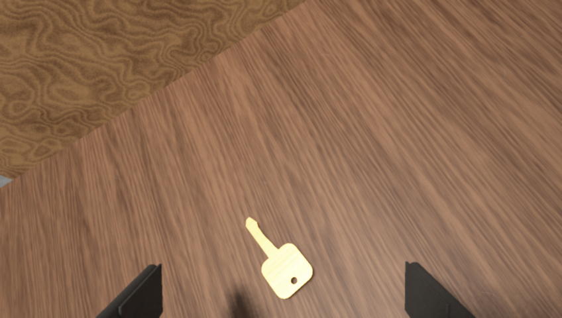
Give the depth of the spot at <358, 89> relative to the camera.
Around 9.9in.

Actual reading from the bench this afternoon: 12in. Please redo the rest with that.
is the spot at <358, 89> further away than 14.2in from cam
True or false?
False.

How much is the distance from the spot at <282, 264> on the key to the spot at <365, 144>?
Around 4in.

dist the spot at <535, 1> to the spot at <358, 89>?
Around 5.4in.

